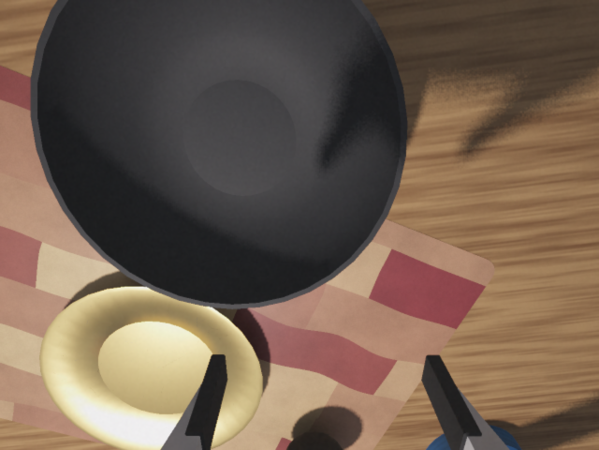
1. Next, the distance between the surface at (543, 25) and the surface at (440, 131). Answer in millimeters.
approx. 75 mm
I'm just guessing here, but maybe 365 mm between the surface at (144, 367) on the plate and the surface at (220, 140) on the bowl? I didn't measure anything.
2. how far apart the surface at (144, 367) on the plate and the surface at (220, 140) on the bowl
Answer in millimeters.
approx. 189 mm
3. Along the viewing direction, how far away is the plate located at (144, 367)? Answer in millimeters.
approx. 256 mm
